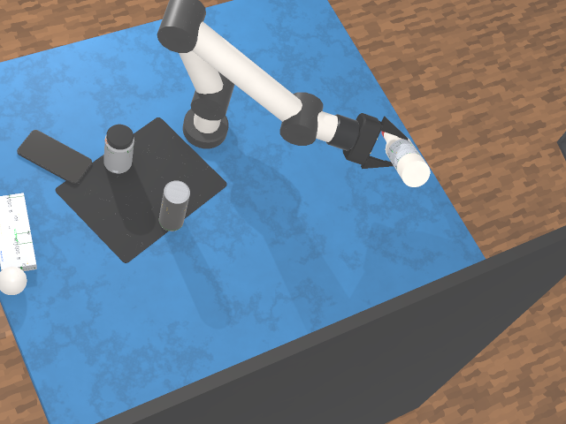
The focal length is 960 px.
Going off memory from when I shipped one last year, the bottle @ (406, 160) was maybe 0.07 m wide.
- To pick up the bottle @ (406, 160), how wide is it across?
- Looks like 0.06 m.
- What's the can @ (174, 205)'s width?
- About 0.05 m across.
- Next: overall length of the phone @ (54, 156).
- It's about 0.15 m long.
